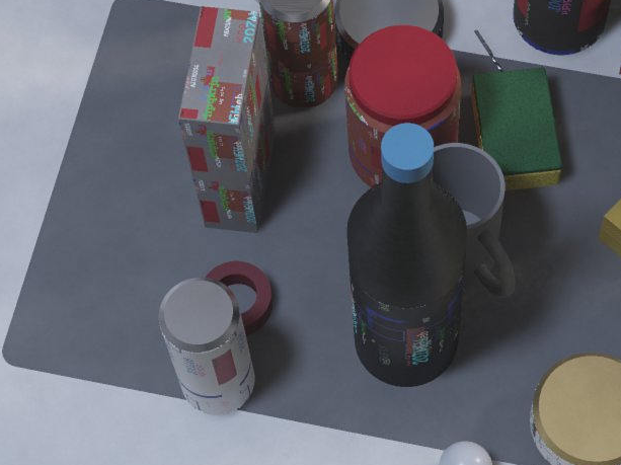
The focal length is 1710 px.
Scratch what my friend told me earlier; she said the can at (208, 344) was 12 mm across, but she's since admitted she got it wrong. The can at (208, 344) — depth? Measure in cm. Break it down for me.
Actual size ≈ 5.0 cm
Edges: (171, 358), (244, 334)
Size in the image = √((244 − 171)² + (358 − 334)²) = 77 px
Depth = focal length × actual size / size in the image = 1710 × 5.0 / 77 = 111.0 cm
